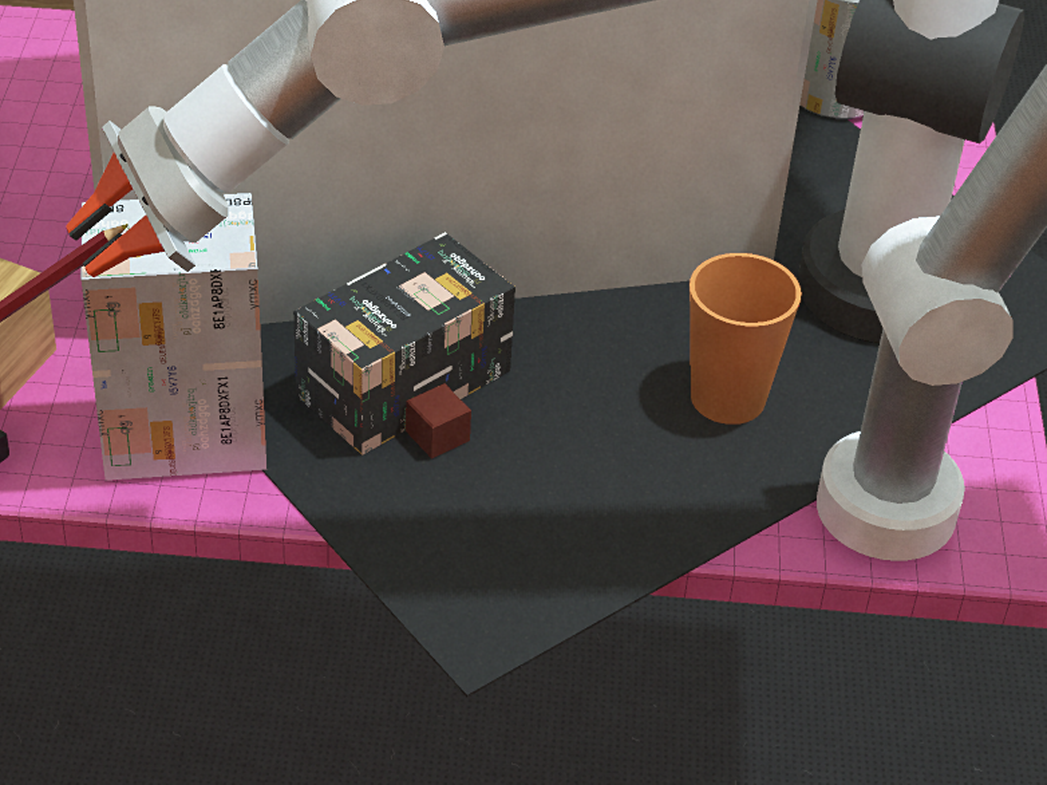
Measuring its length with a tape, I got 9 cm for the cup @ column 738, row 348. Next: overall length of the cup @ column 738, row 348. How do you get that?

Real size = 9.0 cm, as given
There's nothing to calculate: the length is 9.0 cm.
